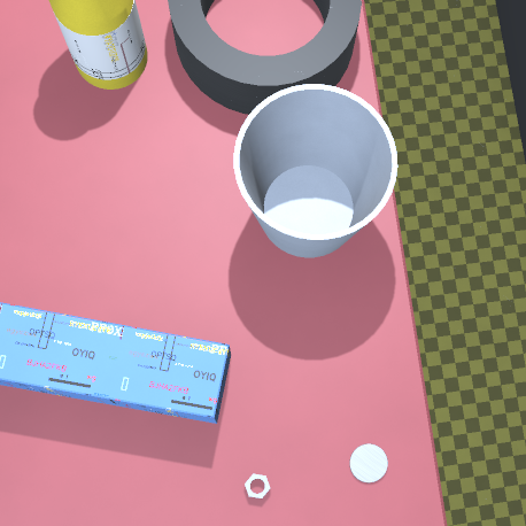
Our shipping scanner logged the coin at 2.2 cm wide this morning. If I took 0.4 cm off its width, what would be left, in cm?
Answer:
1.8 cm.
